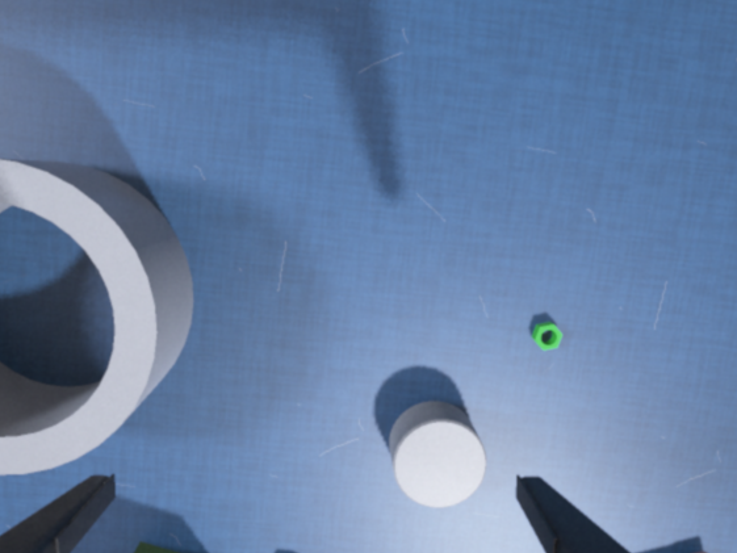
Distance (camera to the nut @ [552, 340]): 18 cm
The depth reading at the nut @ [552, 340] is 18 cm.
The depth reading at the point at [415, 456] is 17 cm.
